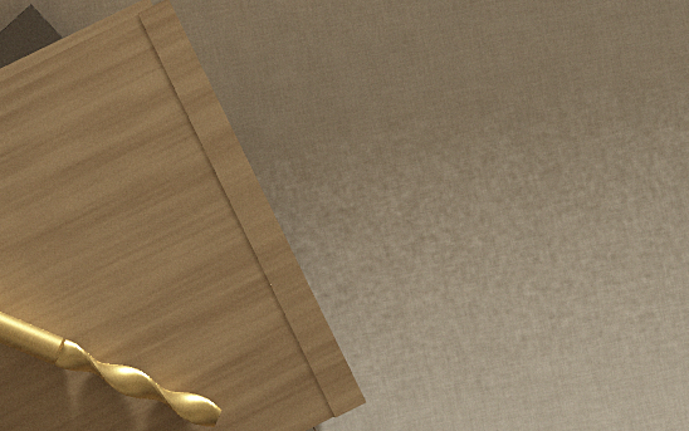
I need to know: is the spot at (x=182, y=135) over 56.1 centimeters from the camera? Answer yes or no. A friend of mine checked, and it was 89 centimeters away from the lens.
yes
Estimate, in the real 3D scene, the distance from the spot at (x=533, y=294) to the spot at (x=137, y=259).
around 69.9 centimeters
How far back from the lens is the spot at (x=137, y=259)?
around 88.7 centimeters
